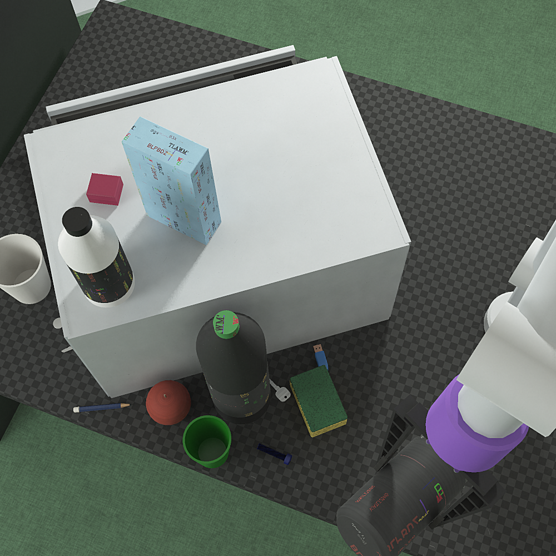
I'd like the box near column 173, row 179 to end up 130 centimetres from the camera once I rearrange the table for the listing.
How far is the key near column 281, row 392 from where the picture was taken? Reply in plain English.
127 centimetres, roughly.
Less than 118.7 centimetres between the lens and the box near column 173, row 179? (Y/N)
Y.
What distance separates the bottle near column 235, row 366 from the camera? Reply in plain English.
103.1 centimetres or so.
